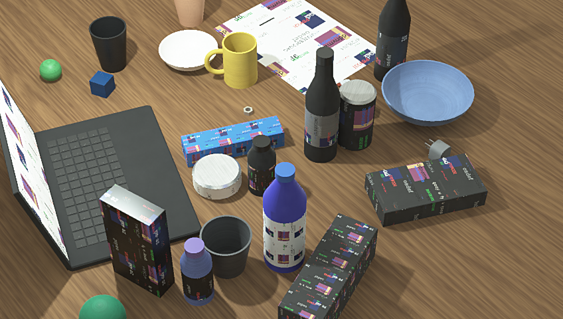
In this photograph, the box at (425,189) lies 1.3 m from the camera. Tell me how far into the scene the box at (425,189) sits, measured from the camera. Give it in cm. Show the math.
Distance ≈ 130.0 cm (as stated)
So the depth is 130.0 cm.
